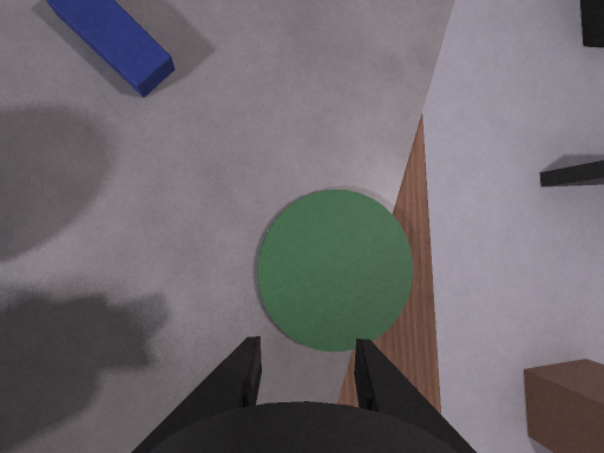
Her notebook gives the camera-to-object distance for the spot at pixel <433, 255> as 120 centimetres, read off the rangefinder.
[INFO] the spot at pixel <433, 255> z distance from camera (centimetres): 120
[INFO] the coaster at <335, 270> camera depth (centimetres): 22
